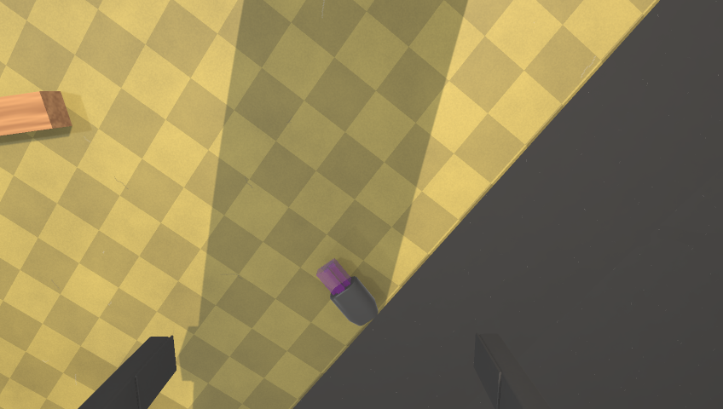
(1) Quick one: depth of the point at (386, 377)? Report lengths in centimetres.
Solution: 98.2 centimeters
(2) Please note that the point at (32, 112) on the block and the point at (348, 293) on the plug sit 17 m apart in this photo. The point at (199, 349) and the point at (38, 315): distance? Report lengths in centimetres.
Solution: 9.4 centimeters
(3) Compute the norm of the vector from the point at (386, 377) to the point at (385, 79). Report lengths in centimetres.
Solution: 94 centimeters
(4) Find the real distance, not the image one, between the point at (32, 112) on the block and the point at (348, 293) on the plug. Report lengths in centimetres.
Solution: I think there's been a mix-up: it looks like 17.1 centimeters, not 17 m.
